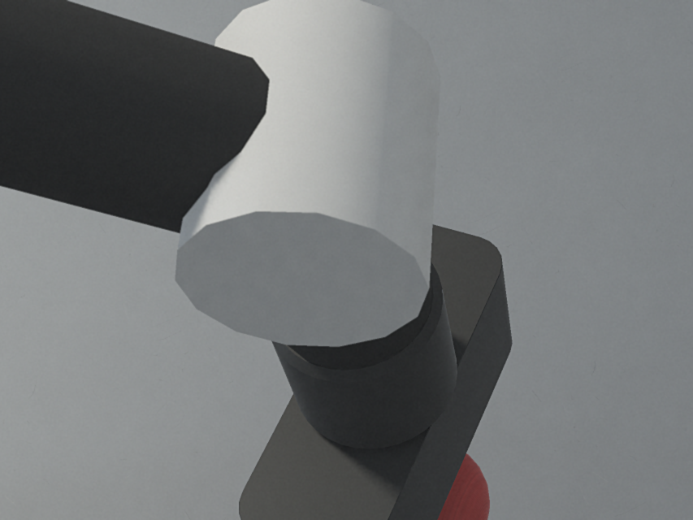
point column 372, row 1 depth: 0.955 m
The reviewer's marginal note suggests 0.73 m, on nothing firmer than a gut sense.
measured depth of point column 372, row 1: 0.955 m
